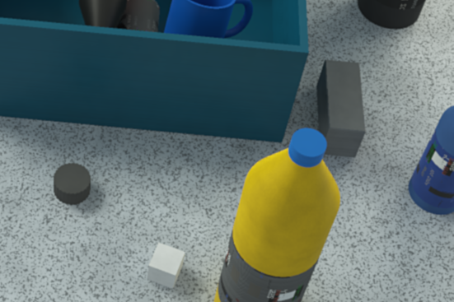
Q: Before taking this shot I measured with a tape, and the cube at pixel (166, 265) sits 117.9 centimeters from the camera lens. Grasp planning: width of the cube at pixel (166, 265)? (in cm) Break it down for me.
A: Depth = 117.9 cm (your figure)
Endpoints: (150, 260), (180, 270)
Apparent size = √((180 - 150)² + (270 - 260)²) = 32 px
Focal length ≈ 980 px
True size = depth × apparent size / focal length = 117.9 × 32 / 980 = 3.8 cm
